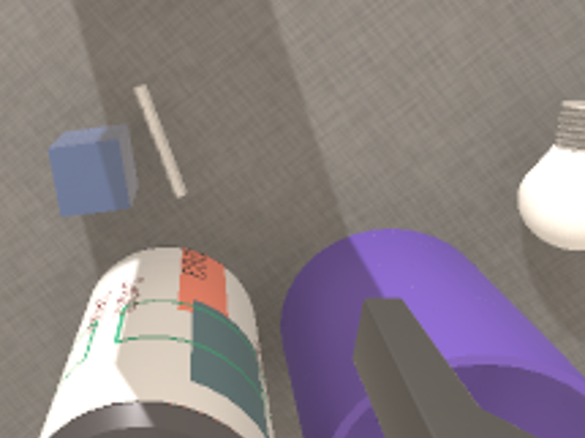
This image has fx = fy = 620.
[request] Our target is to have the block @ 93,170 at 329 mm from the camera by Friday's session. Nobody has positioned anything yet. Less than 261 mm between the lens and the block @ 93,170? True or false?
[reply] true
